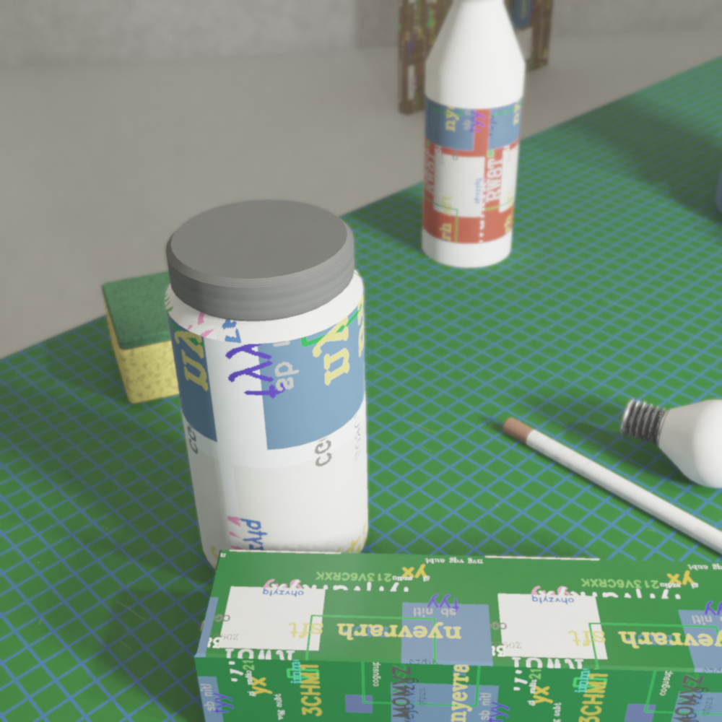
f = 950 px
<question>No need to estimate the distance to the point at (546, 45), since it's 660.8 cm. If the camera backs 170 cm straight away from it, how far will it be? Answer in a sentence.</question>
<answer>Going by the figure you gave, it's 830.8 cm.</answer>
